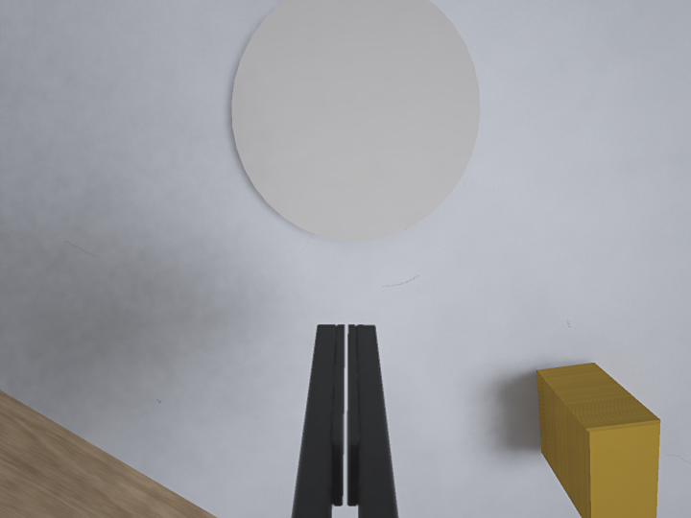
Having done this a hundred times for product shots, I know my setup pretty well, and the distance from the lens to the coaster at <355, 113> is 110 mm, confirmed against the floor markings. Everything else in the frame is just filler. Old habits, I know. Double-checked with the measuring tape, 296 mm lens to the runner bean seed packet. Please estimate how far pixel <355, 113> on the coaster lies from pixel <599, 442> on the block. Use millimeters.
About 119 mm
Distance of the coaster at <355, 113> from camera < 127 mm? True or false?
True
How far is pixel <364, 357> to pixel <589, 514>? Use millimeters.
About 107 mm
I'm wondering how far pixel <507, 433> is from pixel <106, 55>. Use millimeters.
About 191 mm
